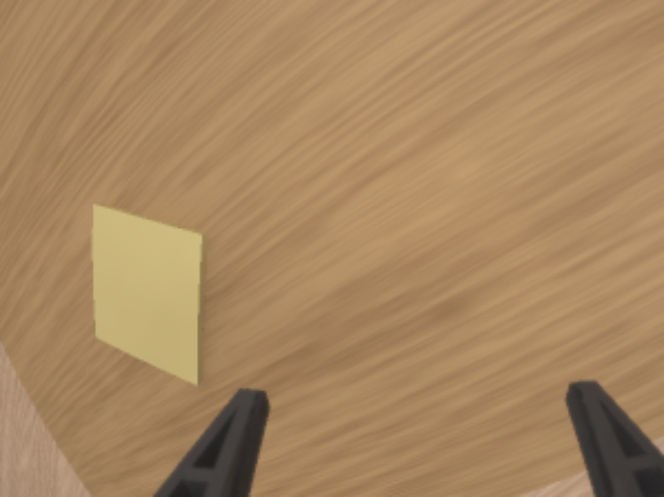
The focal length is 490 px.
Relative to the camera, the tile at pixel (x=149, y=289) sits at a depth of 19.7 centimetres.
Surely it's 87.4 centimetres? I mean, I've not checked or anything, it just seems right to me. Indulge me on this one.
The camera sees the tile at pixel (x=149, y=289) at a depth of 19.7 centimetres.
